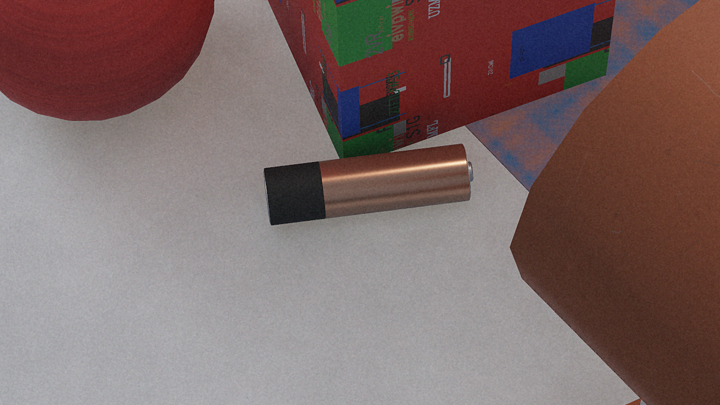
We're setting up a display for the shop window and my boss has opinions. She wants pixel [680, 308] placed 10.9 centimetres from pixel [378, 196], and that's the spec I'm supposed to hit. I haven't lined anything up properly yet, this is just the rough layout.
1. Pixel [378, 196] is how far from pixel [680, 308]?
Around 23.1 centimetres.
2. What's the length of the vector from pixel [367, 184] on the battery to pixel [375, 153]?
Around 1.8 centimetres.
